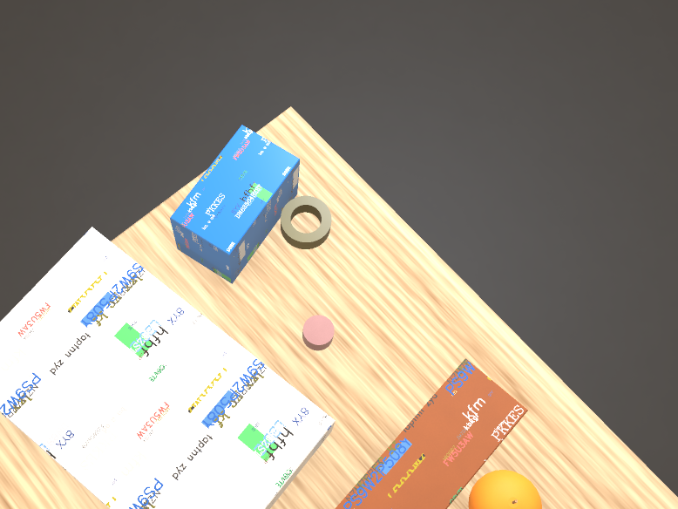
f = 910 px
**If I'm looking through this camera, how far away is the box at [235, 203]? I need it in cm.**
86.6 cm

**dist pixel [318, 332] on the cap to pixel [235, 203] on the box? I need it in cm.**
15 cm

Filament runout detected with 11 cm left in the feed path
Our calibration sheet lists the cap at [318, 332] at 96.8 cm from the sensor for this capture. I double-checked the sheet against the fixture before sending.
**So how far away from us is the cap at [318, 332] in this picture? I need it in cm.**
96.8 cm

